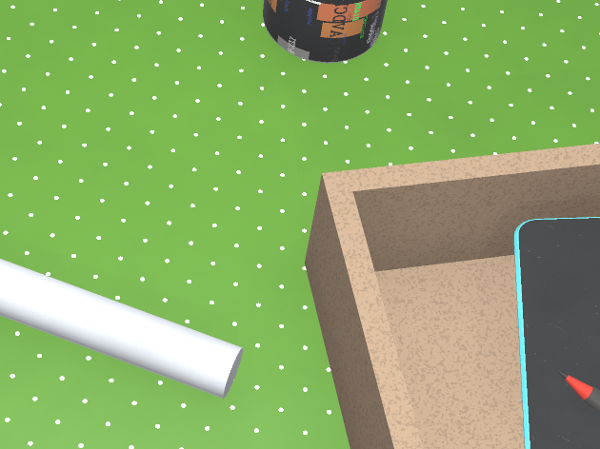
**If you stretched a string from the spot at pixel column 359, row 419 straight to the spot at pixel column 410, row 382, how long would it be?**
They're about 0.053 meters apart.

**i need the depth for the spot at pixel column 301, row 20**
About 0.77 meters from the camera.

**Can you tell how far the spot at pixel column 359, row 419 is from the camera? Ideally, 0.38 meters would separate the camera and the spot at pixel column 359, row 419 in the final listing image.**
About 0.643 meters from the camera.

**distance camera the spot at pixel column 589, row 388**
That's 0.606 meters.

